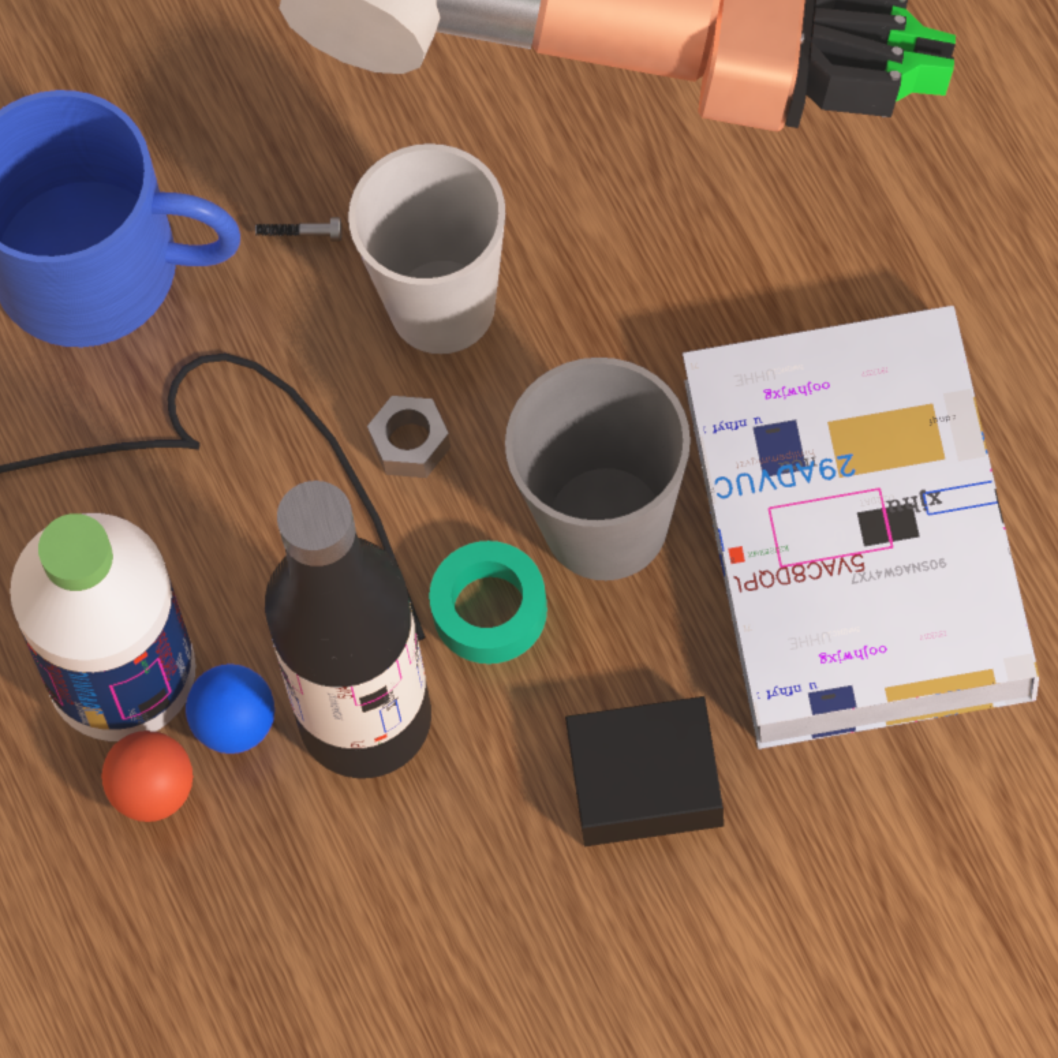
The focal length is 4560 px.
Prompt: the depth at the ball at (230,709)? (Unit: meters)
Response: 2 metres.

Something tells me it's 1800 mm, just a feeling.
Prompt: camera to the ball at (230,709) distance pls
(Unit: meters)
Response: 2 metres.

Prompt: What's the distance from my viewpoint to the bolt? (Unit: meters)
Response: 2.12 metres.

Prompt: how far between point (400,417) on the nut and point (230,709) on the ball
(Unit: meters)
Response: 0.17 metres.

